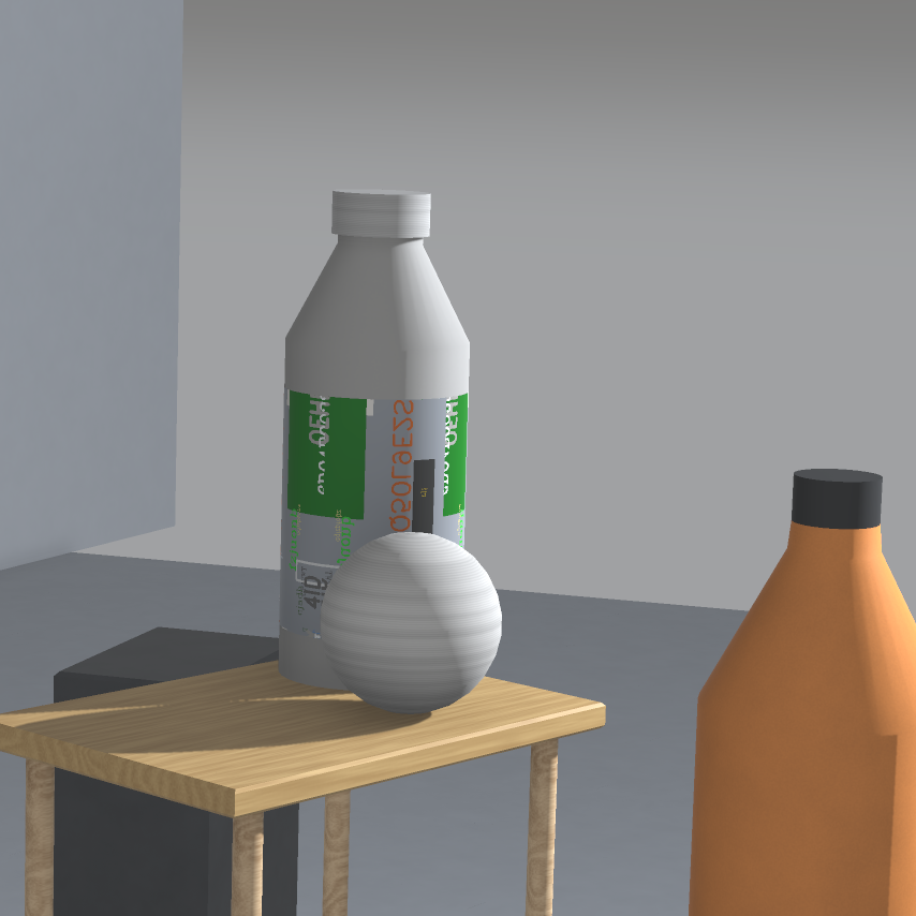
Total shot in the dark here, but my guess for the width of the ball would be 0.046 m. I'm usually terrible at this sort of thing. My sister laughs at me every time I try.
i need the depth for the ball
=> 0.795 m.
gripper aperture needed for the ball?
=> 0.052 m.
